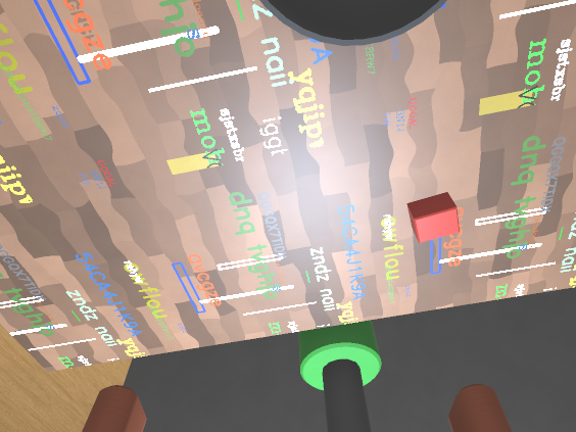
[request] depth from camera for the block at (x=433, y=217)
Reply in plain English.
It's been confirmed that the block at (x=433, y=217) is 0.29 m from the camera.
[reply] 0.29 m.
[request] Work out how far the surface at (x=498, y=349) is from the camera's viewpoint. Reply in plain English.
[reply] 0.49 m.
